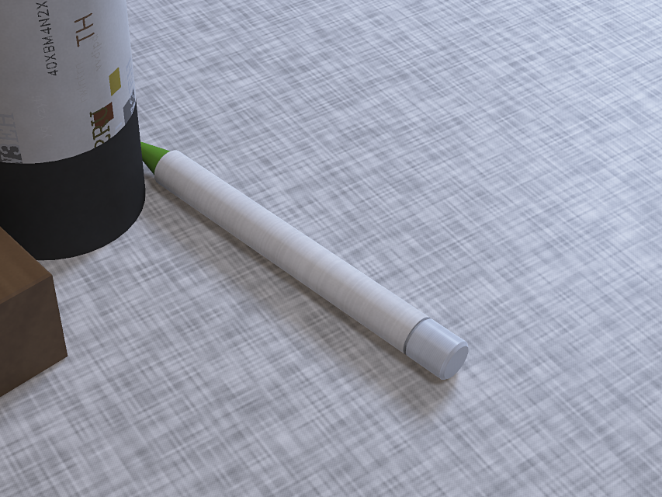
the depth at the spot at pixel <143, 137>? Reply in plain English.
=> It's roughly 41.5 centimetres from the lens.
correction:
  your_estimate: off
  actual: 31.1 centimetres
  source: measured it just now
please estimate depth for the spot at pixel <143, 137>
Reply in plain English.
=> The depth is 31.1 centimetres.
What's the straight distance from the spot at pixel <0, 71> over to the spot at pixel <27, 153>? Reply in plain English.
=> It comes to 2.2 centimetres.
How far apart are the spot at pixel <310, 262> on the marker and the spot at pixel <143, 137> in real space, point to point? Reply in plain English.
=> Straight line: 7.3 centimetres.
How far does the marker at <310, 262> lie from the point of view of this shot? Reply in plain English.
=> It's 26.5 centimetres away.
